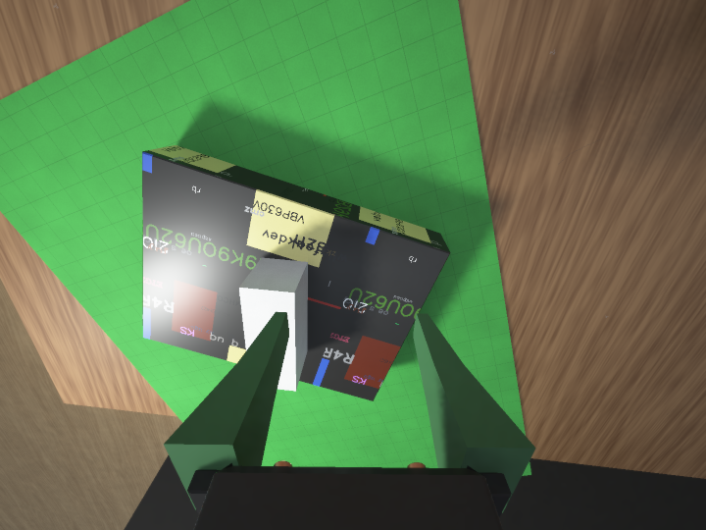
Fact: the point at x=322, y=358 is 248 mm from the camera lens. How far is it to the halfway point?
124 mm
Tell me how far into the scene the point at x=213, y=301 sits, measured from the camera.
229 mm
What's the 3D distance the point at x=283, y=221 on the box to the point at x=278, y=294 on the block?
49 mm
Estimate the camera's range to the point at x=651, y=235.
223 mm
